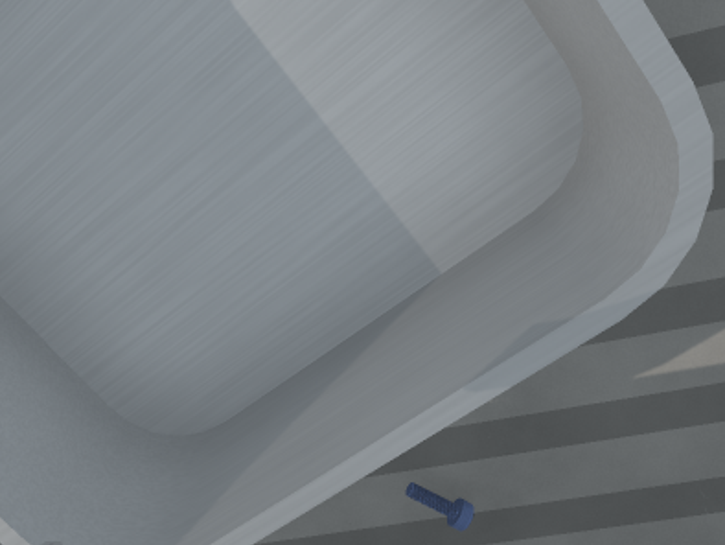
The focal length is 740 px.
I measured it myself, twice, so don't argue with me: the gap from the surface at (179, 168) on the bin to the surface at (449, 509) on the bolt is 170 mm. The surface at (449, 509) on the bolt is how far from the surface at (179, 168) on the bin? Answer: 170 mm.
